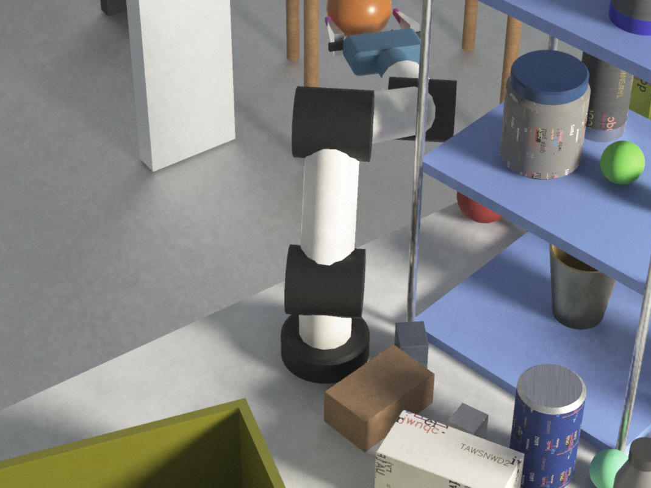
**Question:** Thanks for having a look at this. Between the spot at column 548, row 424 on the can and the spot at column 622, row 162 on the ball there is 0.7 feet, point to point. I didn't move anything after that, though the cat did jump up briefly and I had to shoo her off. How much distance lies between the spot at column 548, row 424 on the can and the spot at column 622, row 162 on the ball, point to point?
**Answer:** From what you told me, 0.7 feet.

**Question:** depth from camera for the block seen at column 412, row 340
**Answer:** Depth: 4.6 feet.

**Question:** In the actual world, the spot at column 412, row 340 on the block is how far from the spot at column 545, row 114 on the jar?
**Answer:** I get 0.8 feet.

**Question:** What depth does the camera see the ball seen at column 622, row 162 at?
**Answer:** The depth is 4.2 feet.

